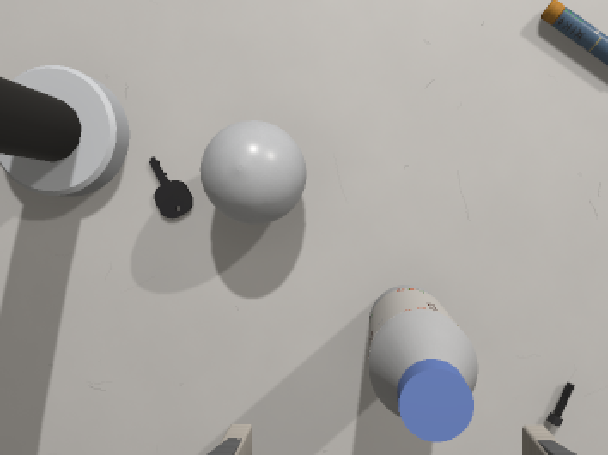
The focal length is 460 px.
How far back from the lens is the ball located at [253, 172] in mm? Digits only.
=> 270
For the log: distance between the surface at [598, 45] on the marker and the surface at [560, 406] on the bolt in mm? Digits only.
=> 248
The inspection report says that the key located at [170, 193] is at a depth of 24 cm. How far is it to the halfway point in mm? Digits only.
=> 120
